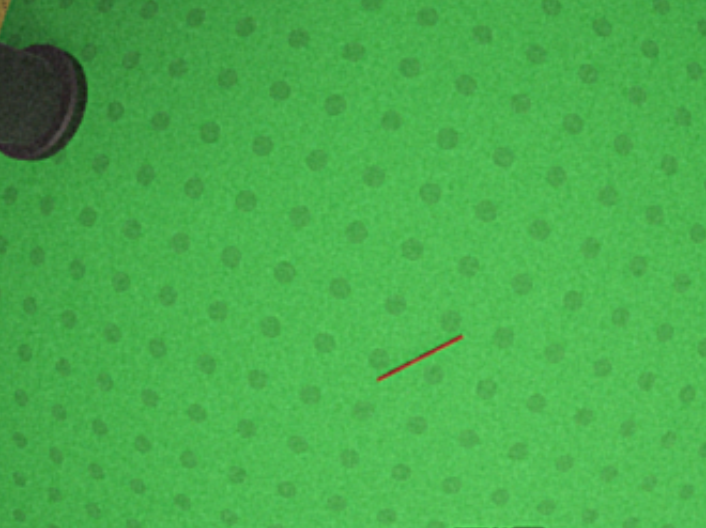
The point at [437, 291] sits 15.3 inches from the camera.
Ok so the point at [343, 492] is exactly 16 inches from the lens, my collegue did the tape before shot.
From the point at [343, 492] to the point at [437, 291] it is 6.6 inches.
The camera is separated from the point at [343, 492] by 16 inches.
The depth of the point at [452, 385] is 15.5 inches.
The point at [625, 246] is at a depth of 14.8 inches.
